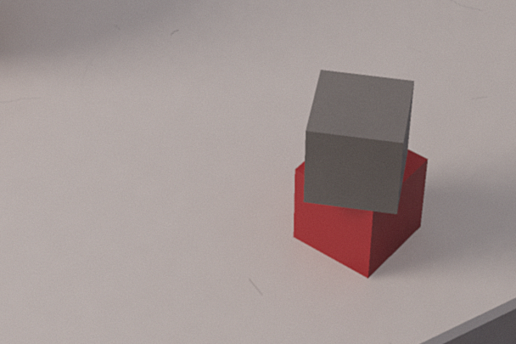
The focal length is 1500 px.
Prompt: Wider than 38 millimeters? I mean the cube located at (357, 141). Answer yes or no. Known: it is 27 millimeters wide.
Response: No

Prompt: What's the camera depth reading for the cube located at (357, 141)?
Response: The camera is separated from the cube located at (357, 141) by 394 millimeters.

